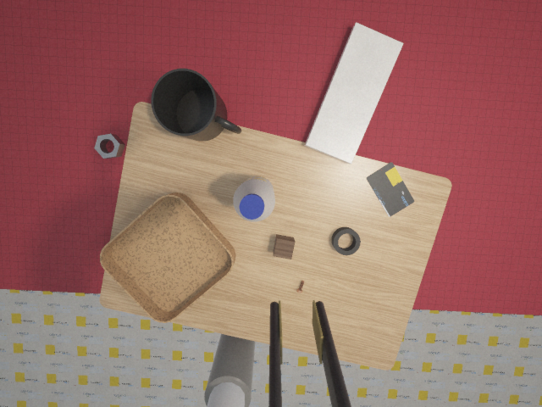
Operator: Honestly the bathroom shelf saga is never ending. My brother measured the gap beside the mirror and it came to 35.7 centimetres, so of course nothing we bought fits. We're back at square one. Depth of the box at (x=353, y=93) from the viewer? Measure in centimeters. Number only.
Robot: 50.6
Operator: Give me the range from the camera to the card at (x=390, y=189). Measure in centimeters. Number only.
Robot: 54.9
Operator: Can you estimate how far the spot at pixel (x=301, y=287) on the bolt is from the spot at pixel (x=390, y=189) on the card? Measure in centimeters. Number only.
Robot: 24.4
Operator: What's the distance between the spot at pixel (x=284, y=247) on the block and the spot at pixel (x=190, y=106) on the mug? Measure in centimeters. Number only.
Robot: 29.3
